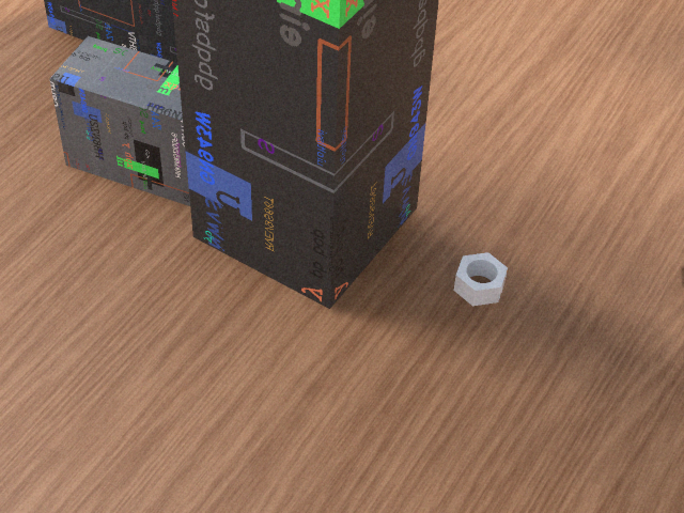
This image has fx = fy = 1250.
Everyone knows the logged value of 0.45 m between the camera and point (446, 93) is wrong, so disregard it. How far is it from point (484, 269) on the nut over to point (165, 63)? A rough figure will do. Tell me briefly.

About 0.16 m.

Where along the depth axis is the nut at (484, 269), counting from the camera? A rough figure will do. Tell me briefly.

0.53 m.

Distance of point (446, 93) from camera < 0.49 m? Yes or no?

No.

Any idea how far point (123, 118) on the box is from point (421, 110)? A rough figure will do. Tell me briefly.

Roughly 0.13 m.

